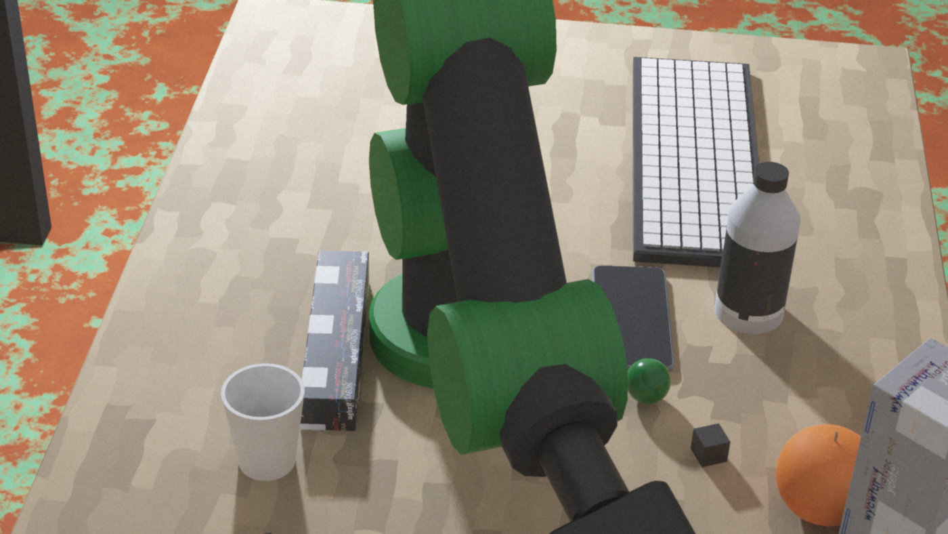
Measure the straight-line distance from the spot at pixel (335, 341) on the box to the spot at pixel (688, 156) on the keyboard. 0.47 meters
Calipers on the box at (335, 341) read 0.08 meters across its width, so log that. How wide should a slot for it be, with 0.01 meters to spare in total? 0.09 meters
